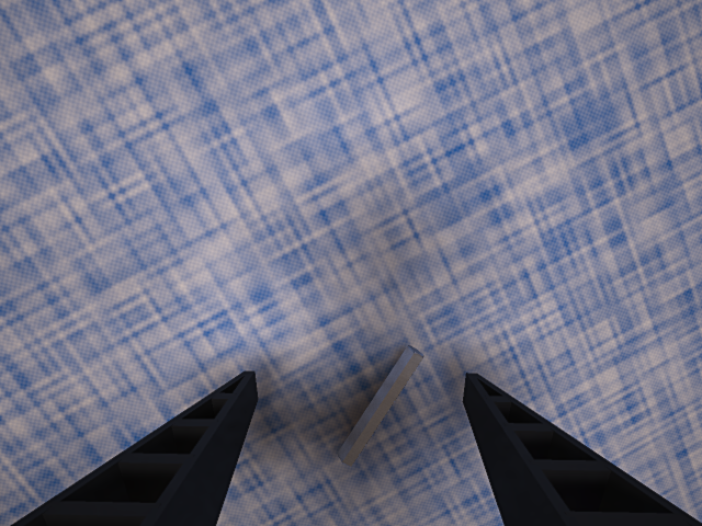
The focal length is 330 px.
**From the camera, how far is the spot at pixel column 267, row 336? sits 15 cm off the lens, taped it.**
The stated value is 15 cm.

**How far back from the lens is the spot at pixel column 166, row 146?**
13.4 cm.

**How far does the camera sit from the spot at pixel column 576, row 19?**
The camera is 14.4 cm from the spot at pixel column 576, row 19.

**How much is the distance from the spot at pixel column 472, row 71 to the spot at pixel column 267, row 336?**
I get 14.9 cm.

